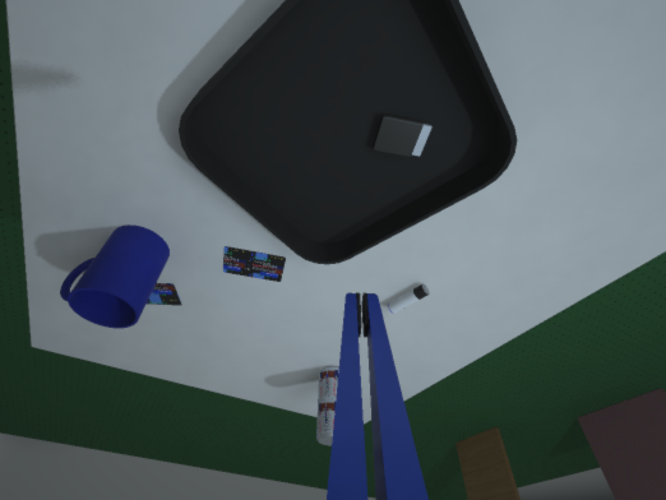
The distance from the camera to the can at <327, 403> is 25 inches.
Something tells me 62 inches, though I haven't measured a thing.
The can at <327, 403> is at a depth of 25 inches.
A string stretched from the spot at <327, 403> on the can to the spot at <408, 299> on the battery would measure 11 inches.
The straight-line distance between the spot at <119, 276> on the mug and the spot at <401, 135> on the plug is 14 inches.
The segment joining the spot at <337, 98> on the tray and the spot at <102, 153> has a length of 10 inches.
